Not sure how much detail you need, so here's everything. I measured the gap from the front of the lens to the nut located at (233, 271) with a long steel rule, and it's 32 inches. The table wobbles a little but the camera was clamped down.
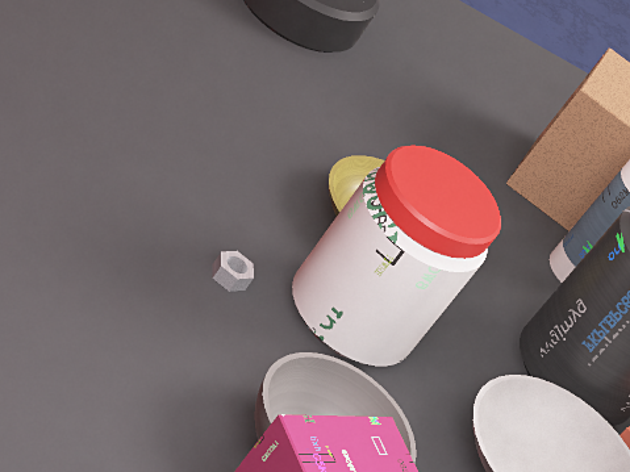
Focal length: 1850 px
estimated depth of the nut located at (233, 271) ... 32 inches
